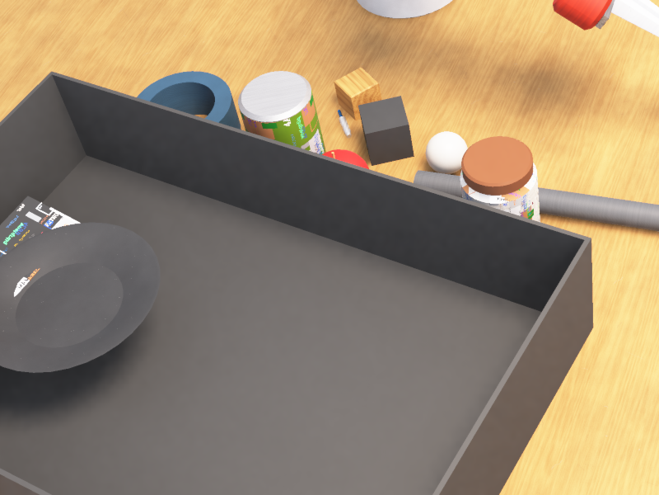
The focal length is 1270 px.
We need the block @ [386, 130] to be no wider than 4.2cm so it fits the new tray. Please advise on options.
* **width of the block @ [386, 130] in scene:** 4.7cm.
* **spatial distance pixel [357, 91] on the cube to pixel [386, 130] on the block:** 8.1cm.
